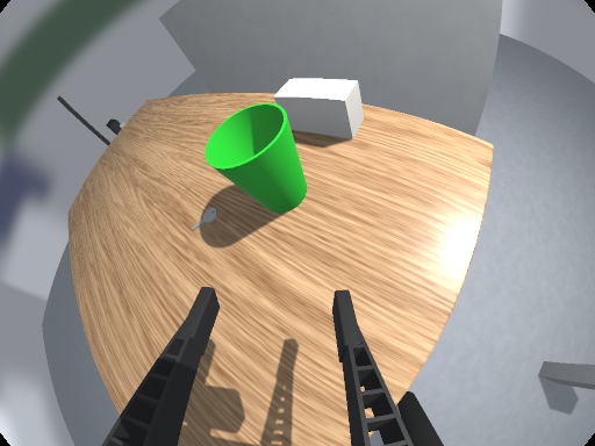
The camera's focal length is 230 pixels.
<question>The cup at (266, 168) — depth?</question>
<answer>7.4 inches</answer>
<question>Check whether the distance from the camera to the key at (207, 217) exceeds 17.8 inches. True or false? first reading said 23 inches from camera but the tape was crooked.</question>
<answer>false</answer>
